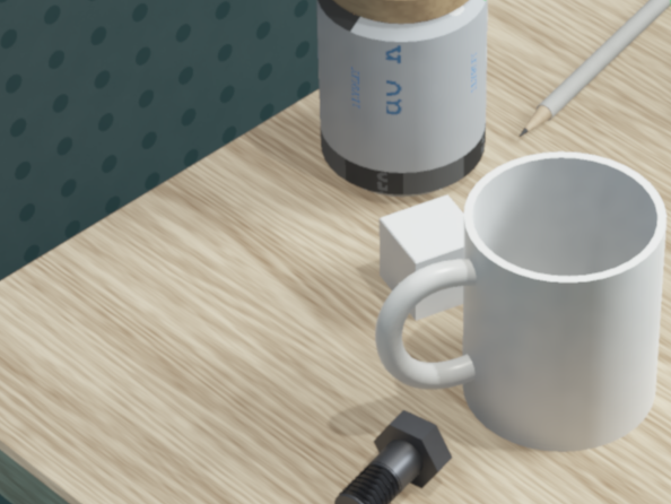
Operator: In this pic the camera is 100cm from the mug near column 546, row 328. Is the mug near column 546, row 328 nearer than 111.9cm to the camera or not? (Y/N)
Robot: Y
